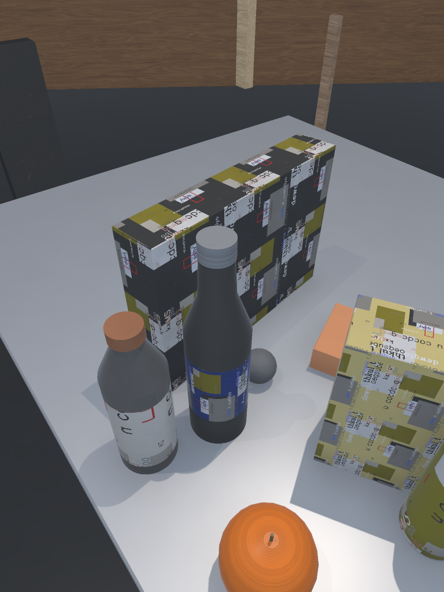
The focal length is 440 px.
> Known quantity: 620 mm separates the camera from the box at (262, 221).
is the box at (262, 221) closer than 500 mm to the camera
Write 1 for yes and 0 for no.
0
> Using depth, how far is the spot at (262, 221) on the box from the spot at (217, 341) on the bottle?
It comes to 228 mm.
